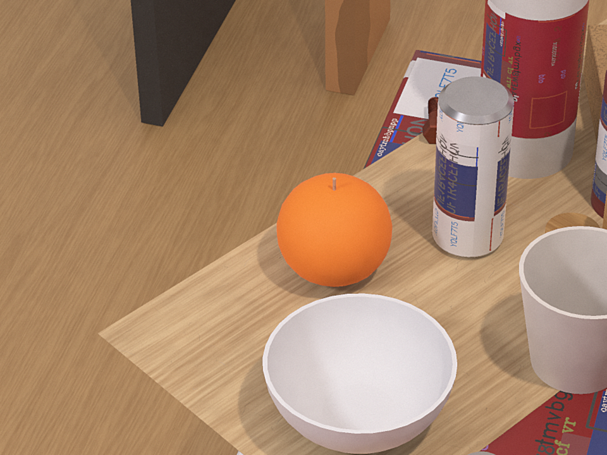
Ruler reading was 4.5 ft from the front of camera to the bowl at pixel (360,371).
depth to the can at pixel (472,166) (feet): 4.6
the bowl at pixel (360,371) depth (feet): 4.5
